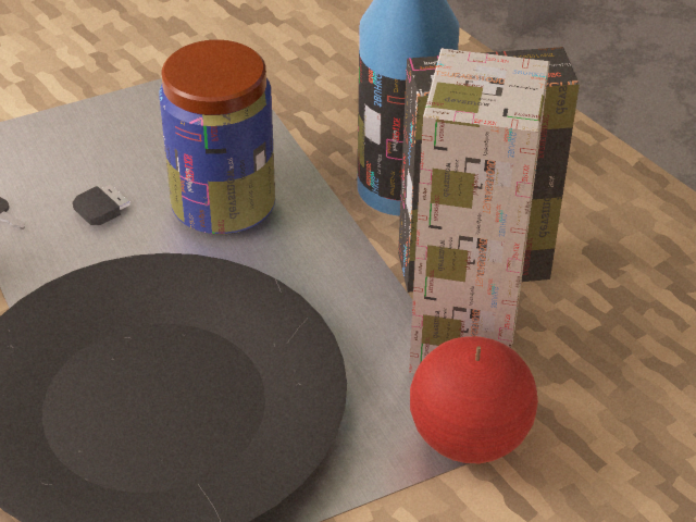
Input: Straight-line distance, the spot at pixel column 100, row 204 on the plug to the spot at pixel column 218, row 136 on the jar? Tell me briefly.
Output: Roughly 129 millimeters.
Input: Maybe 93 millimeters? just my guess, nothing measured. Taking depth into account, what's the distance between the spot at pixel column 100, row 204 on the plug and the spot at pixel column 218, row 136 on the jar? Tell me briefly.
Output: Straight line: 129 millimeters.
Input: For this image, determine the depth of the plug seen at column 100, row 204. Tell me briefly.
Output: Looks like 1016 millimeters.
